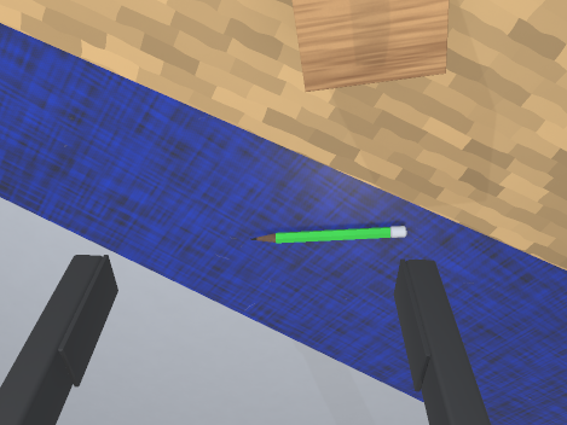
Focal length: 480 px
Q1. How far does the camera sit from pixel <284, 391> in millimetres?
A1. 1970 mm

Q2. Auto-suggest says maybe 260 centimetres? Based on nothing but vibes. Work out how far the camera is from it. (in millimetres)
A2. 1970 mm

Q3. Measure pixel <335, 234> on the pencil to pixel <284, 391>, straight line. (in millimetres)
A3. 1780 mm

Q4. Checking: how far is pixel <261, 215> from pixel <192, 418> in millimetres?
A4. 2046 mm

